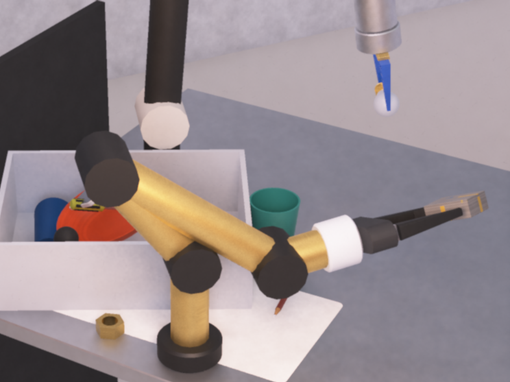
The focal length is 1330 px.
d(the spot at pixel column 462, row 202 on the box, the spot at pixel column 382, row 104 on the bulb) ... 0.48 m
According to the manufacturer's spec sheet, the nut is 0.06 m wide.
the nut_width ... 0.06 m
